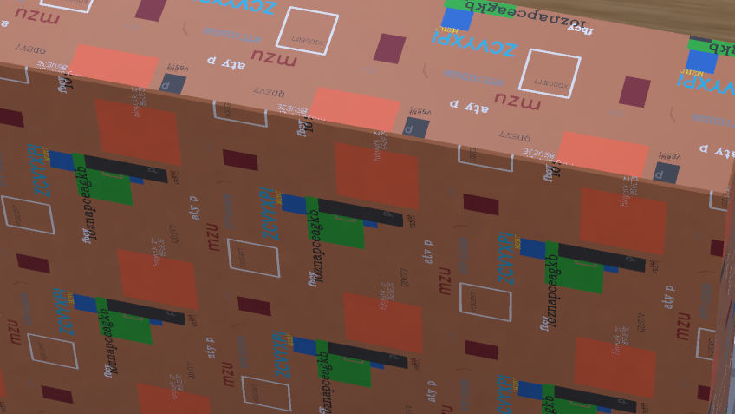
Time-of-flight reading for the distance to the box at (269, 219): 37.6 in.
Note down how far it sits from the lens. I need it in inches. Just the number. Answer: 37.6
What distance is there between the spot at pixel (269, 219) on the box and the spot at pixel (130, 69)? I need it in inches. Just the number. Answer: 2.5
